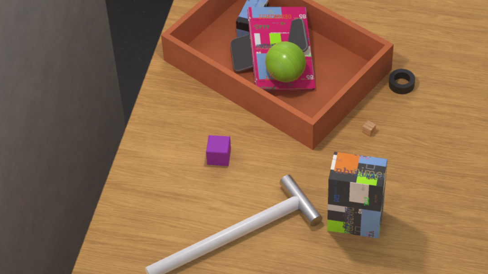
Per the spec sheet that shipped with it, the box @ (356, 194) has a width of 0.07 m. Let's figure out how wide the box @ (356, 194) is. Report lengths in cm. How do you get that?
Real size = 7.0 cm, as given
There's nothing to calculate: the width is 7.0 cm.
